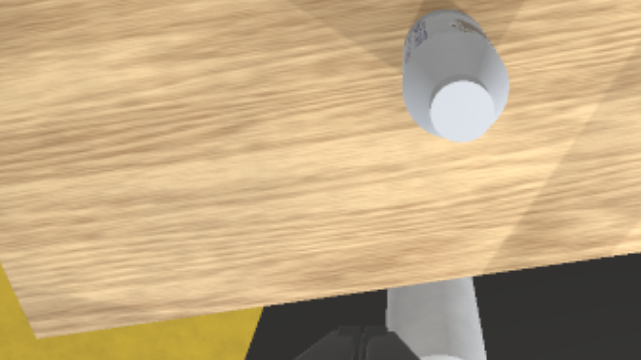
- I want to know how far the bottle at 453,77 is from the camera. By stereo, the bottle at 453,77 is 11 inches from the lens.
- 11 inches
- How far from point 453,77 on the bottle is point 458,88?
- ~0.4 inches
